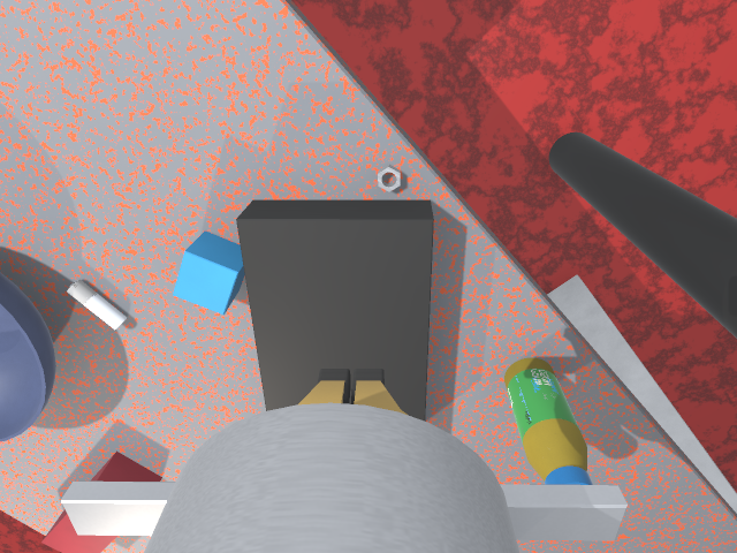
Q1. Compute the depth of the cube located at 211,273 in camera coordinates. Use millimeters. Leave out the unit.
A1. 352

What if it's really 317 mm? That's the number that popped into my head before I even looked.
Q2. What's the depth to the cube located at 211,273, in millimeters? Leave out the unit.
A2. 352

